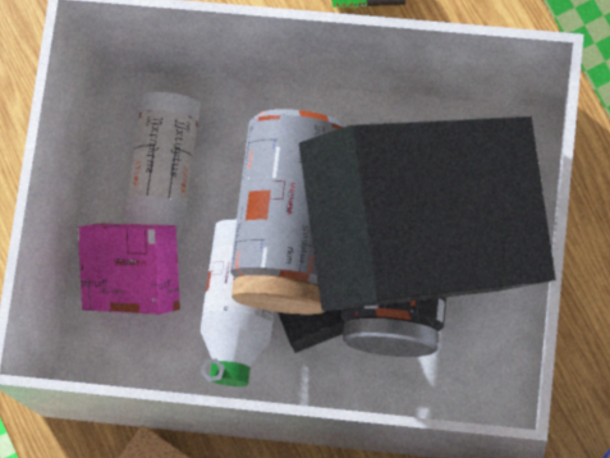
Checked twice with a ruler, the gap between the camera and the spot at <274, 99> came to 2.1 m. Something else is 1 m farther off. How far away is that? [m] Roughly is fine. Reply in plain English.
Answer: It works out to 3.1 m.
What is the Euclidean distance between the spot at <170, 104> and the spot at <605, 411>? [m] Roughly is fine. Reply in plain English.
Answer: A string stretched from the spot at <170, 104> to the spot at <605, 411> would measure 0.6 m.
